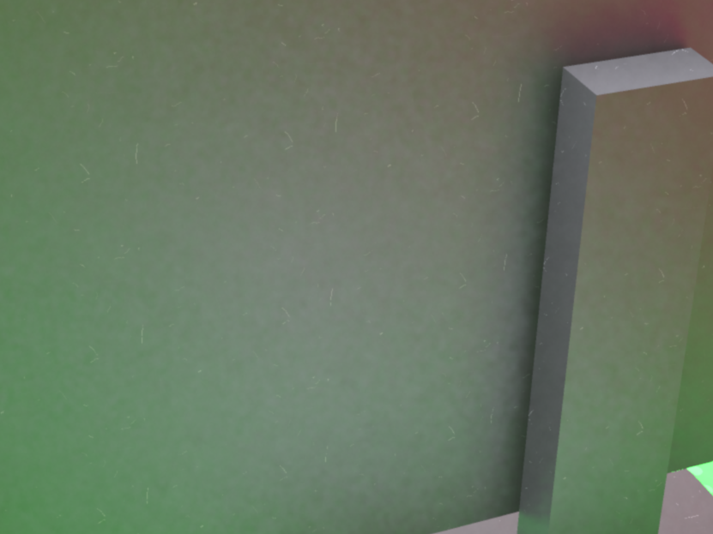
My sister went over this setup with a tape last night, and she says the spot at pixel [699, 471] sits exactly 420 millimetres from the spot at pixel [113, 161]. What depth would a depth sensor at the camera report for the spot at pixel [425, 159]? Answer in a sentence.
The camera is 658 millimetres from the spot at pixel [425, 159].
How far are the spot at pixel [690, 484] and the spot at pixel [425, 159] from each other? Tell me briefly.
305 millimetres
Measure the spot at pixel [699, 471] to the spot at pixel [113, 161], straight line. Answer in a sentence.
I get 420 millimetres.
